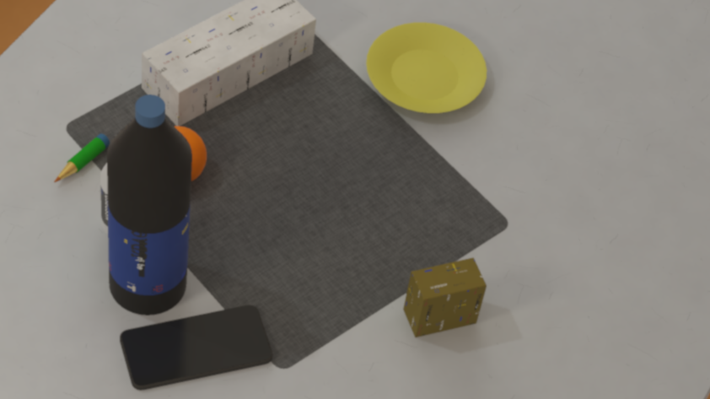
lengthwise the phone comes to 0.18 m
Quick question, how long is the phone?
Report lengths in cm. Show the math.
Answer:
Real size ≈ 18.0 cm, as given
Answer: 18.0 cm
